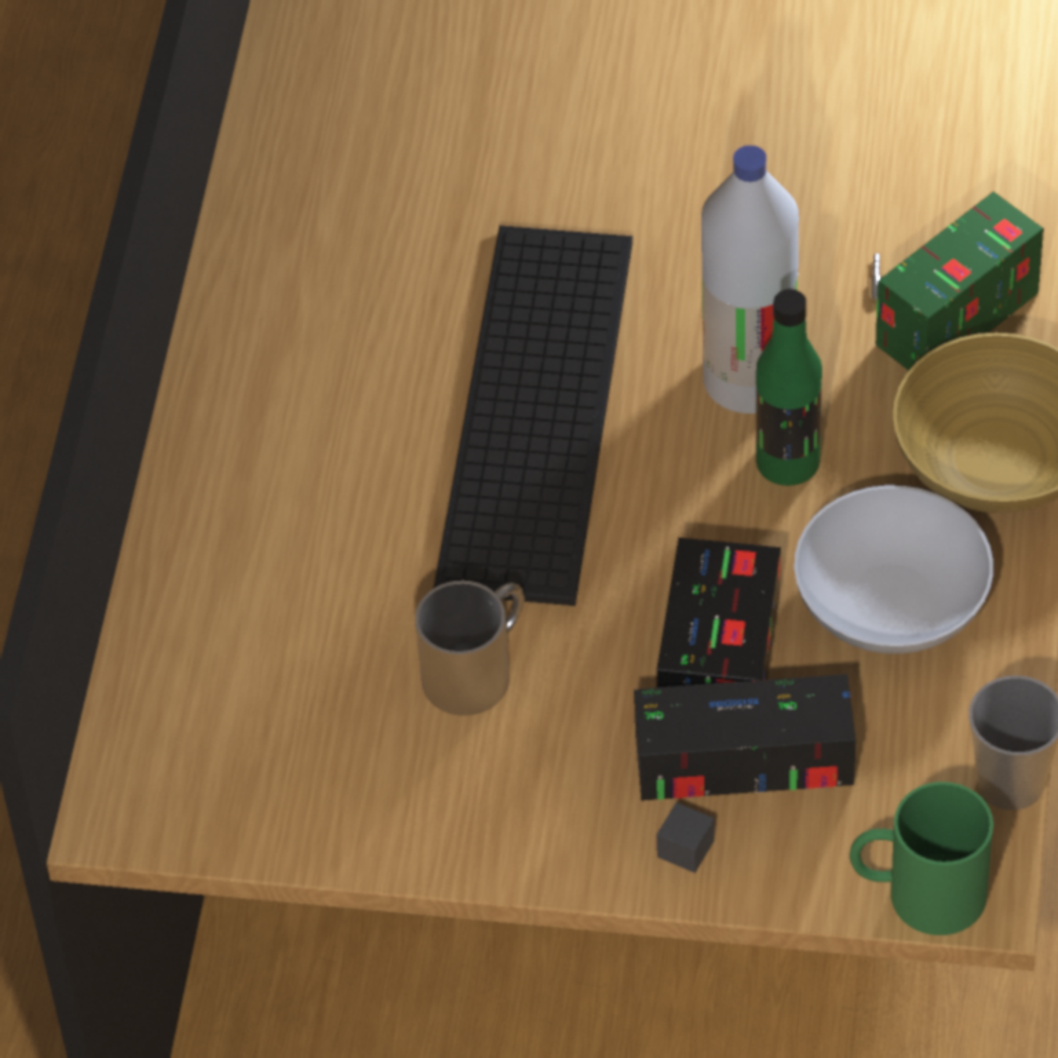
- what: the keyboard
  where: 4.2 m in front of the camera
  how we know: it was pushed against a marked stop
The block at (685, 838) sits 3.89 m from the camera.
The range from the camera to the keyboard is 4.2 m.
